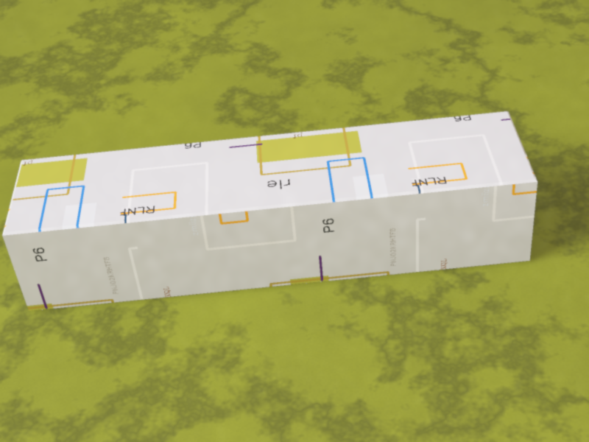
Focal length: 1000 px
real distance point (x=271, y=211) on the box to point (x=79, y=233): 2.7 in
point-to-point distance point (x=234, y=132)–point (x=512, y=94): 5.2 in
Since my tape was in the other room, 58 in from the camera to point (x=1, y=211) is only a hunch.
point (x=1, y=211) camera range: 16.8 in
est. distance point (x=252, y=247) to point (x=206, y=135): 4.3 in
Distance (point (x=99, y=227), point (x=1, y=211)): 3.7 in
